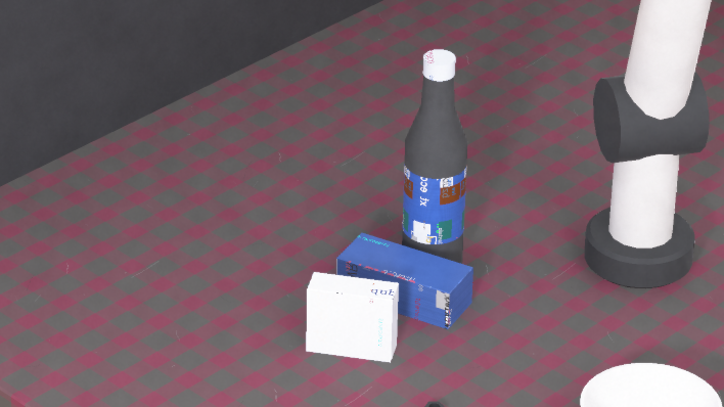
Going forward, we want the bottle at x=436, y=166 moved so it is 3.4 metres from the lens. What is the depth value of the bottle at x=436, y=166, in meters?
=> 2.66 metres
